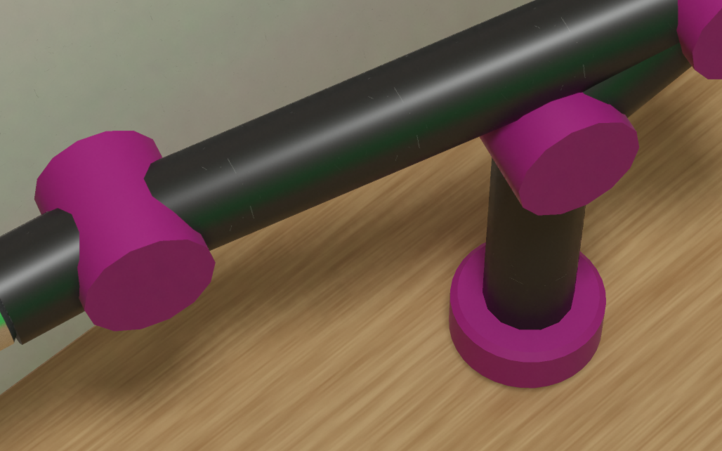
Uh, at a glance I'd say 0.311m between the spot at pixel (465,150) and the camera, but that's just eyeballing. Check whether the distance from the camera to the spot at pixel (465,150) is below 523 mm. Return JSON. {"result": false}
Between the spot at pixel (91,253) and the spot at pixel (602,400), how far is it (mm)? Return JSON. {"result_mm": 335}
